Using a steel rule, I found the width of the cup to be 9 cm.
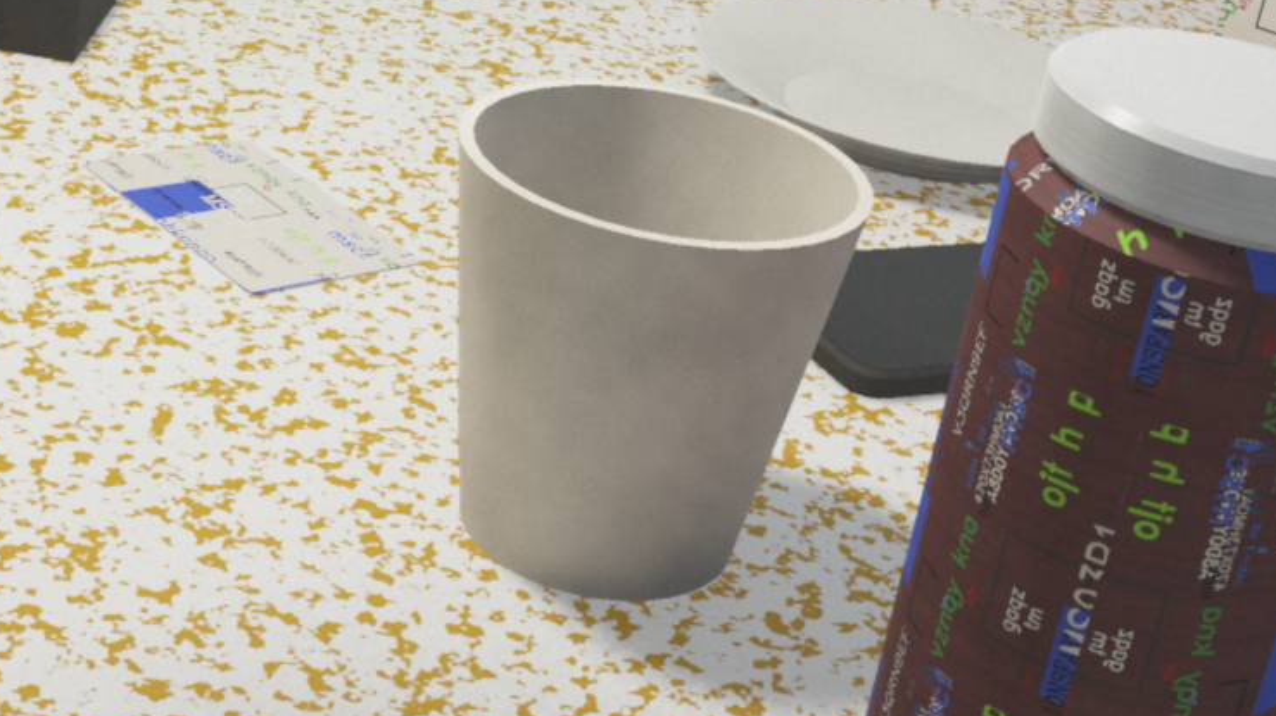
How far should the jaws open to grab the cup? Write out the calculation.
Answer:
Physical size ~ 9.0 cm (from the question)
So the width is 9.0 cm.
